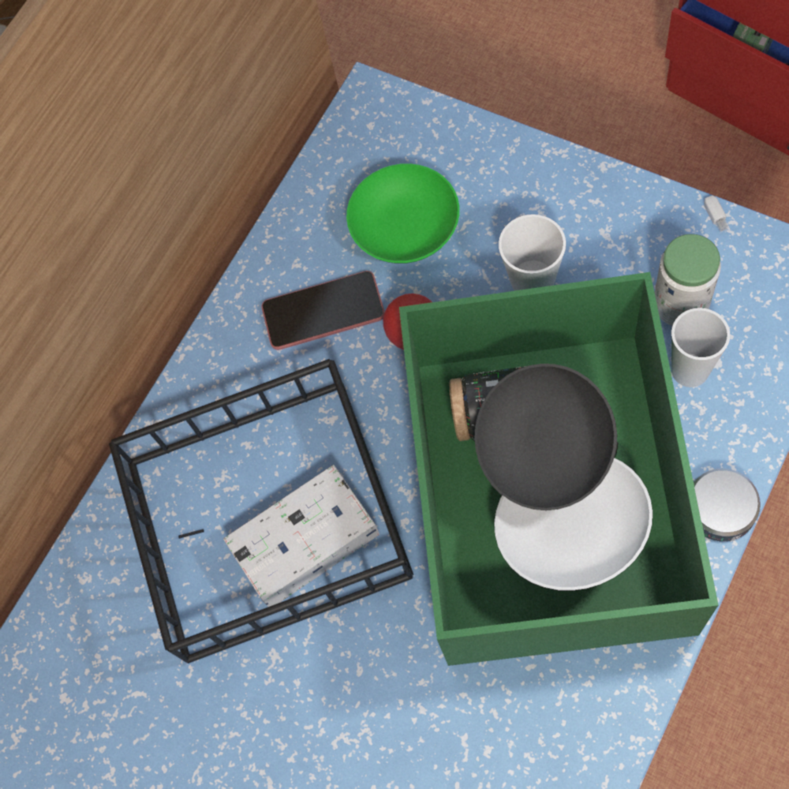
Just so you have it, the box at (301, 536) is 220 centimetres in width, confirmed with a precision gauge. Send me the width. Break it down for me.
220 centimetres can't be right, so I'll go by the picture.
Depth ≈ 149.2 cm
Endpoints: (277, 501), (324, 572)
Apparent size = √((324 - 277)² + (572 - 501)²) = 85 px
Focal length ≈ 1210 px
True size = depth × apparent size / focal length = 149.2 × 85 / 1210 = 10.5 cm
